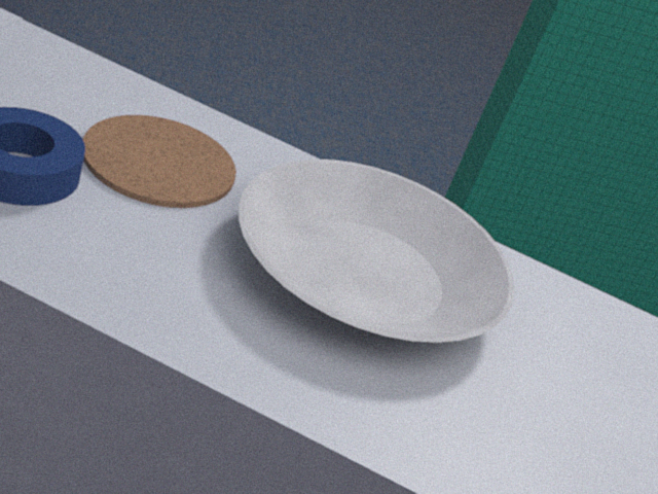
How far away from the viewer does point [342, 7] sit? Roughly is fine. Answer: around 149 inches
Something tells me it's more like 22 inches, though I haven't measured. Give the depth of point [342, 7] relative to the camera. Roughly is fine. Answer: around 149 inches
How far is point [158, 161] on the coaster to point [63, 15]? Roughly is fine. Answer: around 105 inches
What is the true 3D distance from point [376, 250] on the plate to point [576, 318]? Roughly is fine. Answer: around 5 inches
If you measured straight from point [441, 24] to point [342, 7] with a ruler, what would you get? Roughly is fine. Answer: around 18 inches
